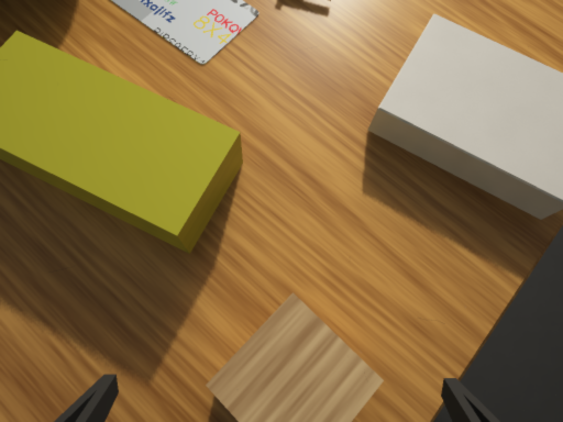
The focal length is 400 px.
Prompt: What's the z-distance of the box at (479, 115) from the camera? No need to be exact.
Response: That's 0.21m.

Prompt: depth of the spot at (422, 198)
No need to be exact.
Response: Maybe 0.21m.

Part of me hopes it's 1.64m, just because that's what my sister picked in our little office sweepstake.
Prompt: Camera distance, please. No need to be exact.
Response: About 0.21m from the camera.

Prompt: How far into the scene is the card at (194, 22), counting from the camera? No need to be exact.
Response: Close to 0.25m.

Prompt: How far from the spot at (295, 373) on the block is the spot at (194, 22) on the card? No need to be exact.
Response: It's about 0.21m.

